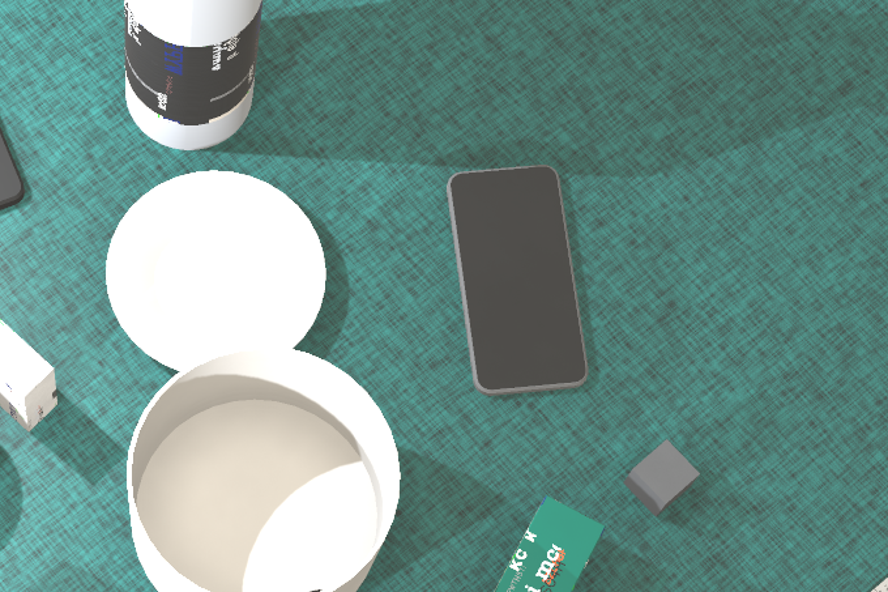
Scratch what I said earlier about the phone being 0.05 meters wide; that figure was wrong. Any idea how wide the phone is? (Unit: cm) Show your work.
Depth ≈ 164.2 cm
Edges: (460, 287), (572, 272)
Apparent size = √((572 − 460)² + (287 − 272)²) = 113 px
Focal length ≈ 2440 px
Physical size = depth × apparent size ÷ focal length = 164.2 × 113 ÷ 2440 = 7.6 cm
